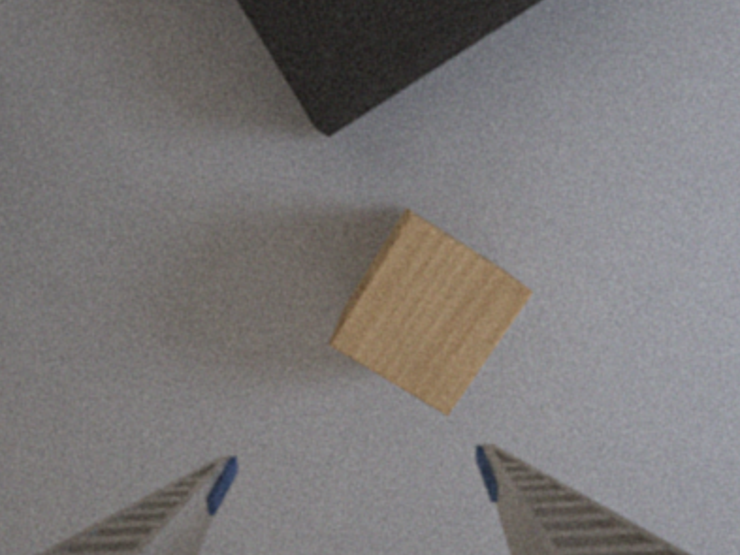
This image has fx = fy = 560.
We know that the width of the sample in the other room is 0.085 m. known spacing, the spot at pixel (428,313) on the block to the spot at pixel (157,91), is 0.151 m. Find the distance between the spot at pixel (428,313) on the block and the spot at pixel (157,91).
0.151 m
